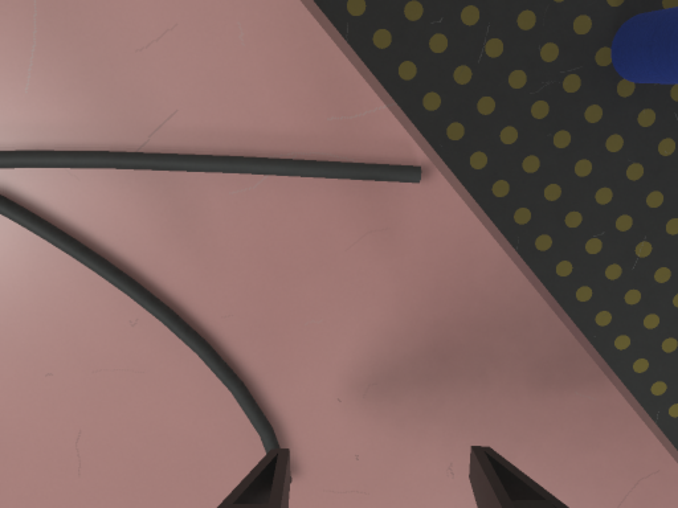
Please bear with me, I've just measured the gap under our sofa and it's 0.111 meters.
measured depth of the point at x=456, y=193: 0.126 meters.
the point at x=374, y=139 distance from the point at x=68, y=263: 0.069 meters.
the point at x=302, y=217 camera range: 0.127 meters.
